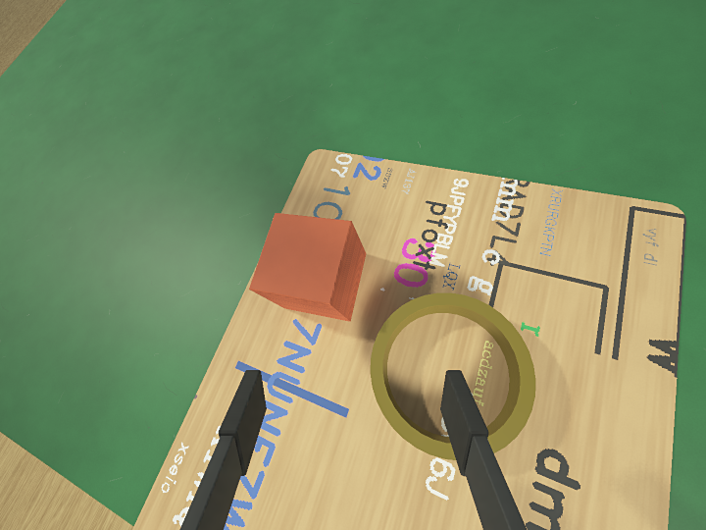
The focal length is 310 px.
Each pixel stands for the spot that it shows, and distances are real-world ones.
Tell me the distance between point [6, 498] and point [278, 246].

About 173.5 centimetres

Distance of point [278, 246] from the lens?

About 19.8 centimetres

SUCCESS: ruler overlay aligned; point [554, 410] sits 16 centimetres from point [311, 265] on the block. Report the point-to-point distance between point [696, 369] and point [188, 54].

About 54.1 centimetres

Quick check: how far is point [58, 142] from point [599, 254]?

About 55.7 centimetres

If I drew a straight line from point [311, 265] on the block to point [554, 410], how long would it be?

16 centimetres

